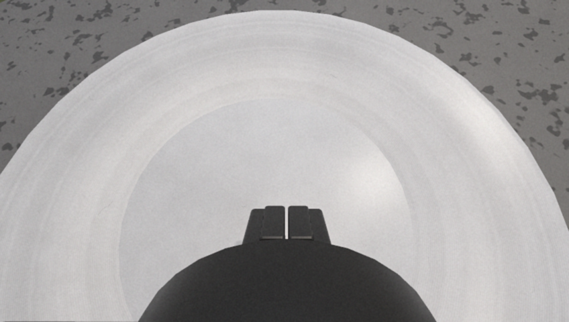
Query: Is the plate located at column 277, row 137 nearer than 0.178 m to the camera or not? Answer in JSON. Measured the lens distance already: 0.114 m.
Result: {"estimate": true}
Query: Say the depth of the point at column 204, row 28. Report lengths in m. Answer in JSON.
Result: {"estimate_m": 0.124}
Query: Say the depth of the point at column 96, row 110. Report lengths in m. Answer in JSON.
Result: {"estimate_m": 0.111}
